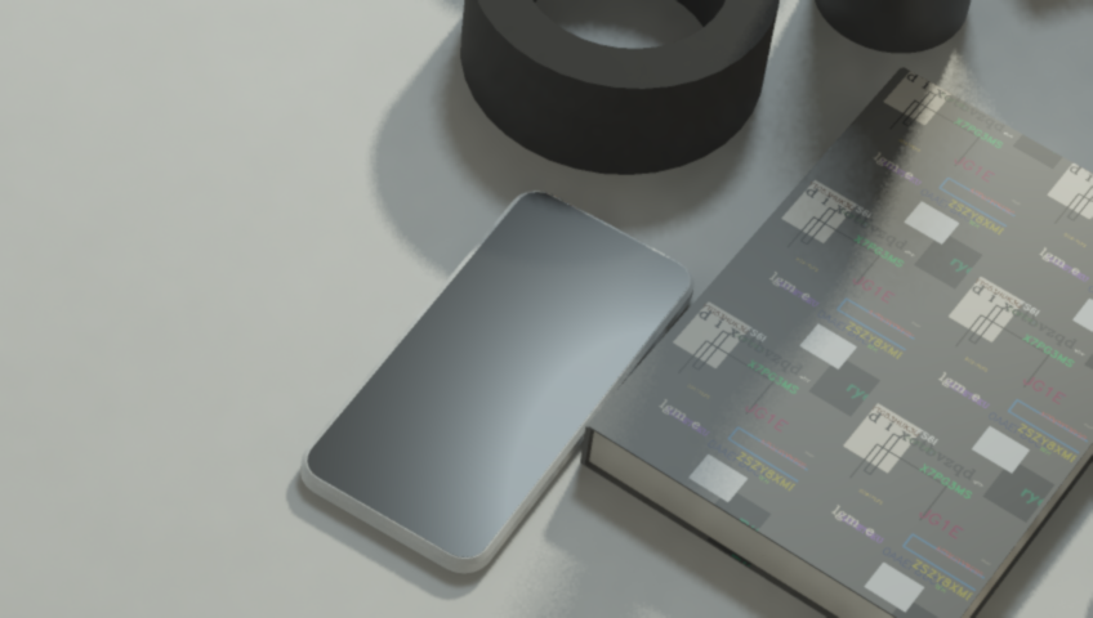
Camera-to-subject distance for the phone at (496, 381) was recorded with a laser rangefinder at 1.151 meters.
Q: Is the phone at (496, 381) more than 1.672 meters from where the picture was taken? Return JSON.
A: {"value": false}
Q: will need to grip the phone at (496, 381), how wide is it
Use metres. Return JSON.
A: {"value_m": 0.074}
